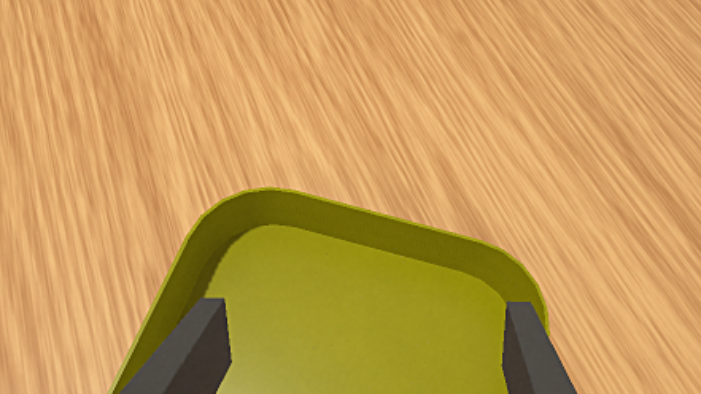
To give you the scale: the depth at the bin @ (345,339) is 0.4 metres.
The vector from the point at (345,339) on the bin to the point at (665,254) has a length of 0.29 metres.
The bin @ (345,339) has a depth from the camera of 0.4 metres.
